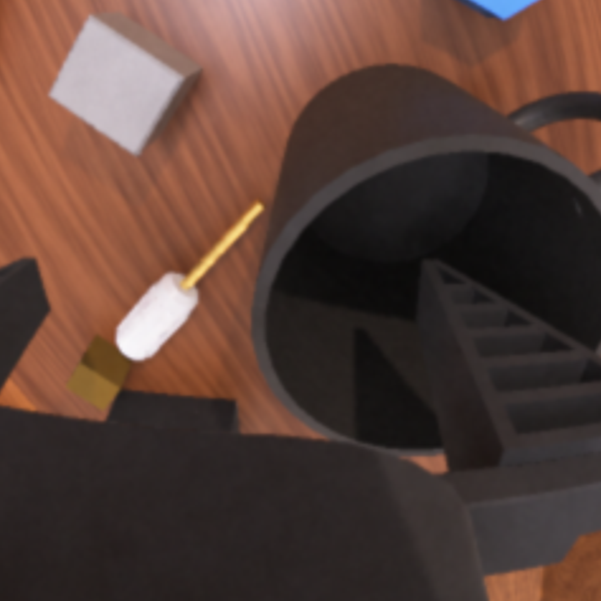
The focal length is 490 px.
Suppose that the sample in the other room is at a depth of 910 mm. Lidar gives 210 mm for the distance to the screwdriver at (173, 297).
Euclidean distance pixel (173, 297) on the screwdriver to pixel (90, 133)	80 mm
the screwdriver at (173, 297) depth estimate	210 mm
